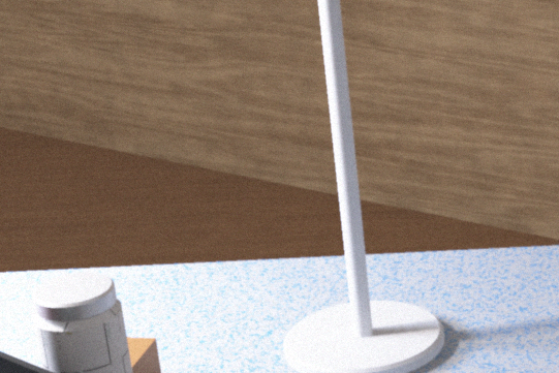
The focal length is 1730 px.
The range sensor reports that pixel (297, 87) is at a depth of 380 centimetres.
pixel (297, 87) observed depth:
380 centimetres
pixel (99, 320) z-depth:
119 centimetres
